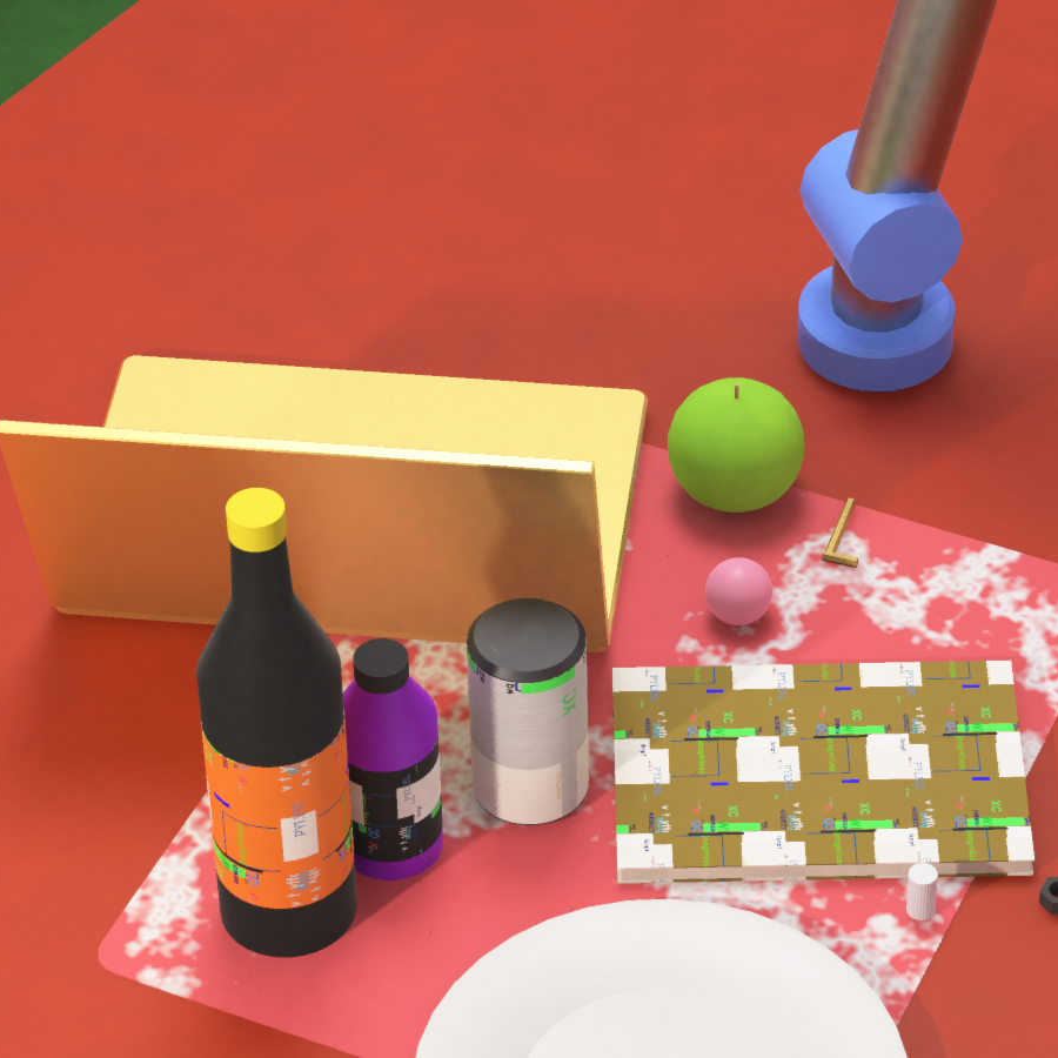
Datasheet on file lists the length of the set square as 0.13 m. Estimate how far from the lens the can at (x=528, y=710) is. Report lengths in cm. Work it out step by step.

True size ≈ 13.2 cm
Endpoints: (525, 598), (530, 824)
Size in pixels = sqrt((530 - 525)^2 + (824 - 598)^2) = 226 px
Focal length ≈ 4510 px
Distance from the camera = focal length * true size / size in pixels = 4510 * 13.2 / 226 = 263.4 cm
